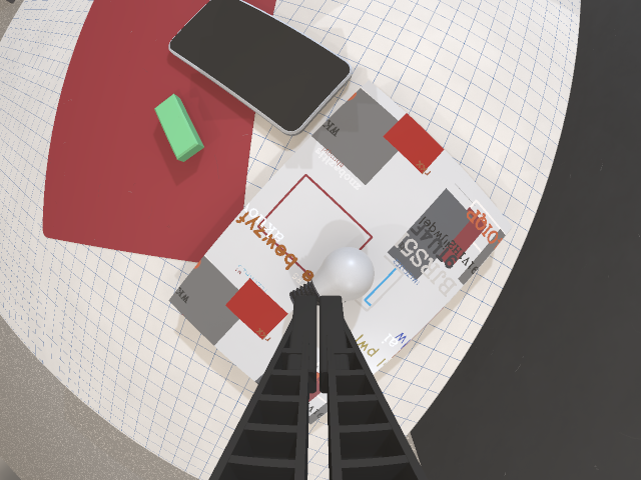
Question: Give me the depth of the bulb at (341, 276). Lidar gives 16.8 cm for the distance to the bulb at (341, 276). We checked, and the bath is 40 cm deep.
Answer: 16.8 cm

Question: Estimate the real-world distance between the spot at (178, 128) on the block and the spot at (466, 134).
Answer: 22.5 cm

